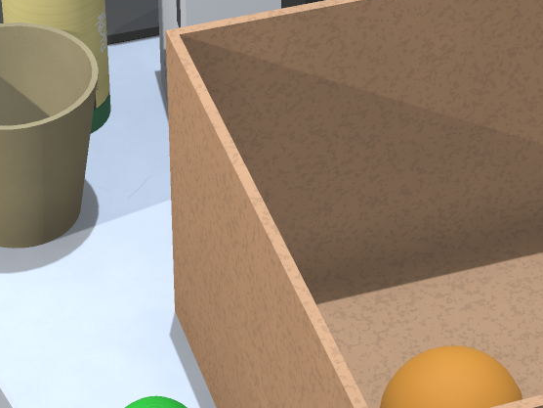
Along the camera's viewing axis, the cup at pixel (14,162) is 100.2cm out.
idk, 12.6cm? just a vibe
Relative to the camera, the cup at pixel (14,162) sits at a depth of 100.2cm.
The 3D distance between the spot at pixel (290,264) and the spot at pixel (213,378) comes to 18.2cm.
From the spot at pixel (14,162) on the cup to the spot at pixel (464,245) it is 23.1cm.
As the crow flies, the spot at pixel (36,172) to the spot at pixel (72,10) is 10cm.
